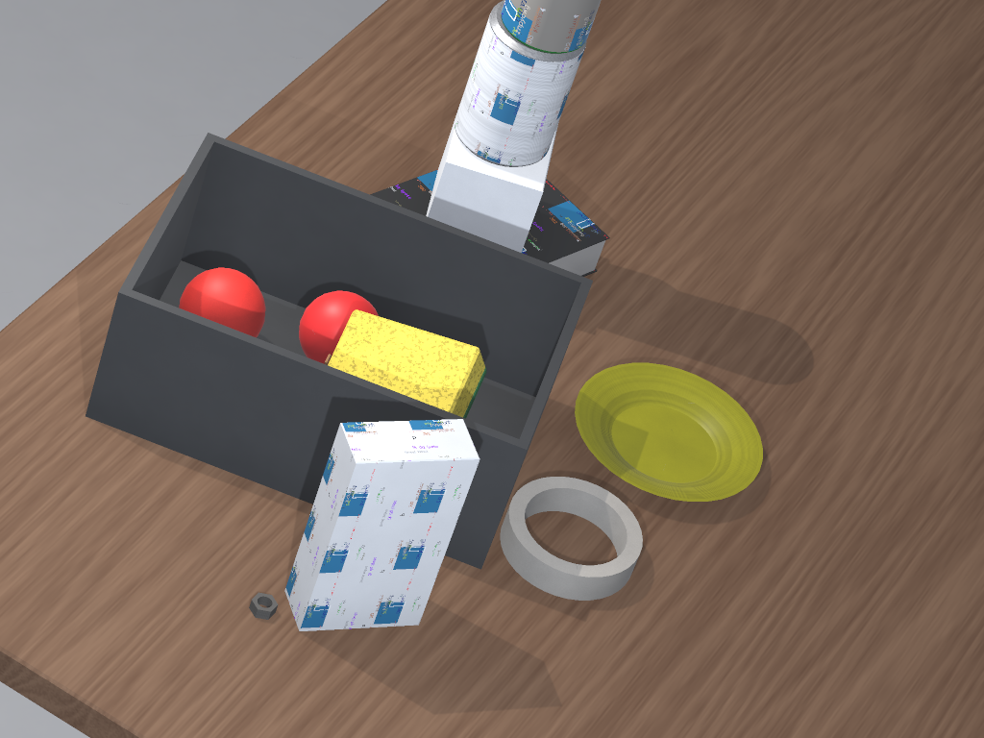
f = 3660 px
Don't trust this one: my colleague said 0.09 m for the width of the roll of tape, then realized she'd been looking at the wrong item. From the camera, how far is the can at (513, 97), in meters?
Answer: roughly 2.69 m
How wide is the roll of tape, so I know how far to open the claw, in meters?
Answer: roughly 0.1 m
